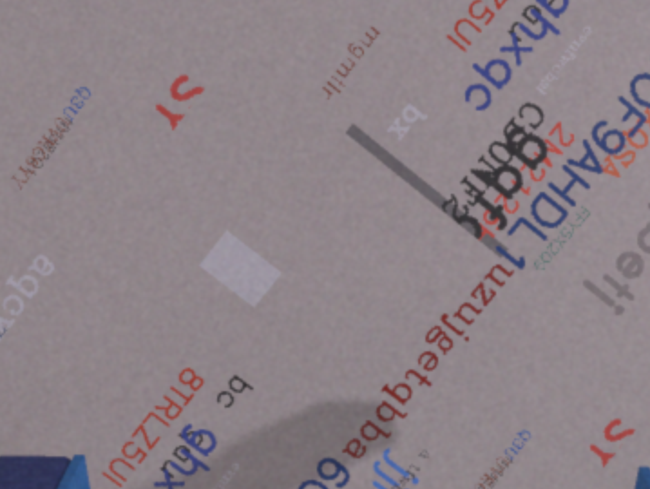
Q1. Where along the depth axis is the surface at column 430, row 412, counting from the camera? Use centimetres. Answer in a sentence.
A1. The surface at column 430, row 412 sits 20.5 centimeters from the camera.

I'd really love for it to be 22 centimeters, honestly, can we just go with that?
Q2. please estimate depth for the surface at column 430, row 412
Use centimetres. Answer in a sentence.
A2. In camera coordinates, the surface at column 430, row 412 has a depth of 20.5 centimeters.

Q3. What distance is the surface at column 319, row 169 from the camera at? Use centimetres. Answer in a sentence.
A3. The surface at column 319, row 169 has a depth from the camera of 19.7 centimeters.

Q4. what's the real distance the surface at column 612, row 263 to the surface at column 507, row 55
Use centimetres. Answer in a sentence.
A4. In the real scene, the surface at column 612, row 263 and the surface at column 507, row 55 are separated by 5.6 centimeters, point to point.

